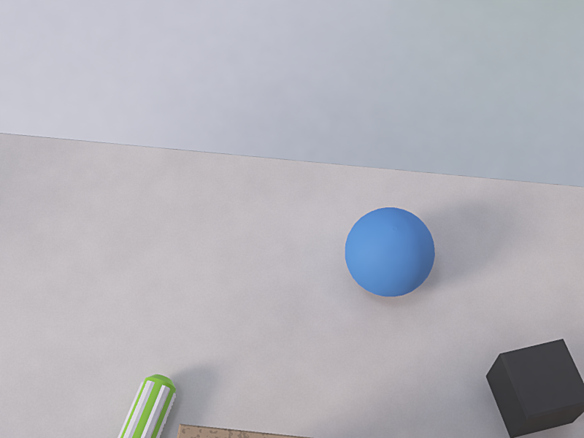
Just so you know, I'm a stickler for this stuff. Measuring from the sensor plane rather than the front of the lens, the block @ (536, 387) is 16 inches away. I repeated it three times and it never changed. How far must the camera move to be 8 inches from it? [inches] 8 inches.
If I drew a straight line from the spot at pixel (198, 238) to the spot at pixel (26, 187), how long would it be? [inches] 5 inches.
